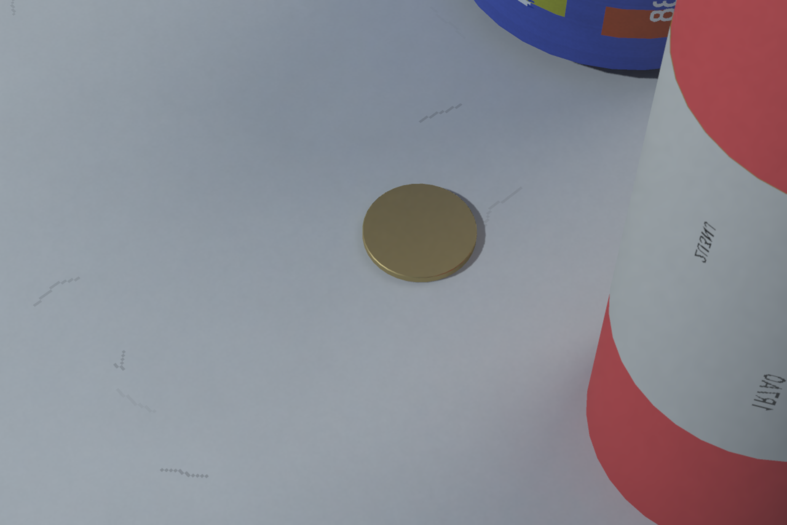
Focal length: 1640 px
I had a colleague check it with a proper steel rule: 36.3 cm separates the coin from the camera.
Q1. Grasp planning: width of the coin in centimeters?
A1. 2.5 cm wide.

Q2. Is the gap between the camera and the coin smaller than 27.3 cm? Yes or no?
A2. no

